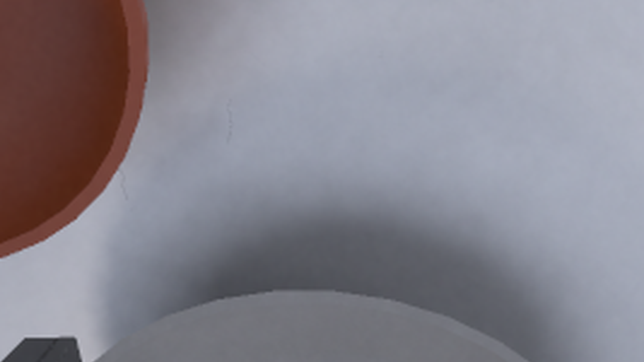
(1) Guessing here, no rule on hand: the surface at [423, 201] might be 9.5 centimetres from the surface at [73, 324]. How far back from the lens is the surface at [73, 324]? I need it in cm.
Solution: Approximately 24.7 centimetres
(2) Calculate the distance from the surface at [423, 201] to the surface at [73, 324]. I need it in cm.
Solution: Approximately 9.4 centimetres
